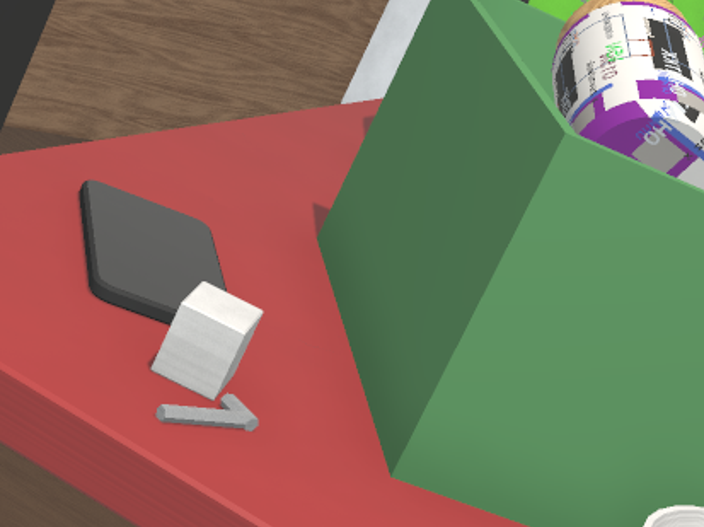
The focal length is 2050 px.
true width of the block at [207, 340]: 32 millimeters
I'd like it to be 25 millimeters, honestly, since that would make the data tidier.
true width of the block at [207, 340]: 32 millimeters
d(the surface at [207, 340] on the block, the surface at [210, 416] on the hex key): 38 millimeters
